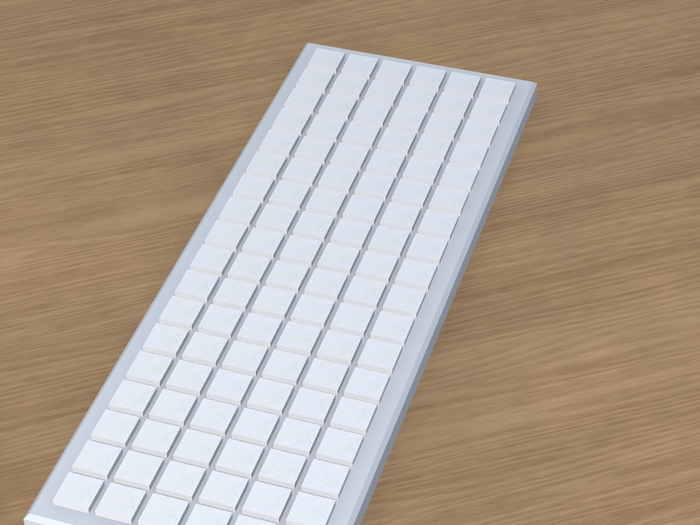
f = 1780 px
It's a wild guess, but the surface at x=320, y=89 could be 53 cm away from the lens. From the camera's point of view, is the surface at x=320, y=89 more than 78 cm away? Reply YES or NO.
YES.

